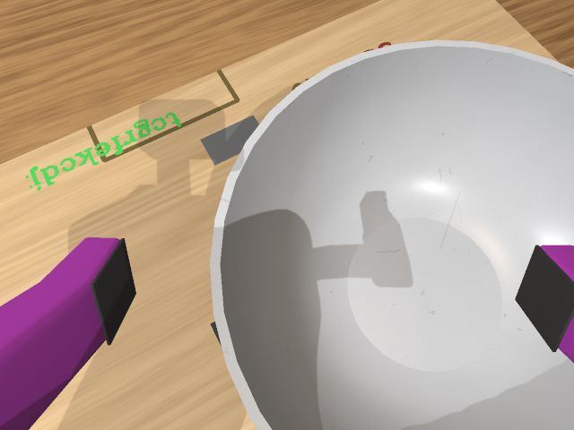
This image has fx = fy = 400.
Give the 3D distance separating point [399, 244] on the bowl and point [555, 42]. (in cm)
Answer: 16.2 cm.
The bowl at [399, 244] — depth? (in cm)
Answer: 18.1 cm.
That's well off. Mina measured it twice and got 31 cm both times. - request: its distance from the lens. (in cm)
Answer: 31 cm.
